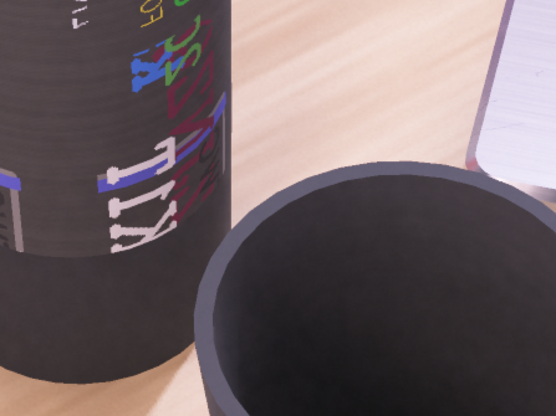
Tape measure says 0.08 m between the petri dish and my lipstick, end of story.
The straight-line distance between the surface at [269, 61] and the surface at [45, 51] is 0.14 m.
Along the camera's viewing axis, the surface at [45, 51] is 0.46 m out.
